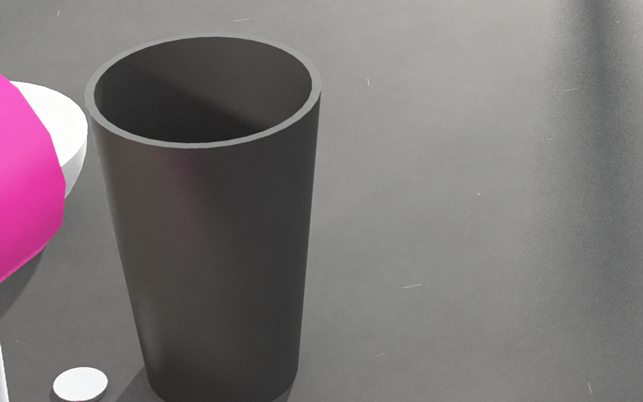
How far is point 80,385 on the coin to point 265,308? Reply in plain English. 3.2 in
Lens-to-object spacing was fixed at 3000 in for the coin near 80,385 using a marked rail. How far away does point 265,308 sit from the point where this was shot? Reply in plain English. 24.8 in from the camera.
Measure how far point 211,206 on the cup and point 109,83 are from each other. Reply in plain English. Straight line: 2.5 in.
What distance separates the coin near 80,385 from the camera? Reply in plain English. It looks closer to 26.2 in, so I'd double-check that 3000 in.
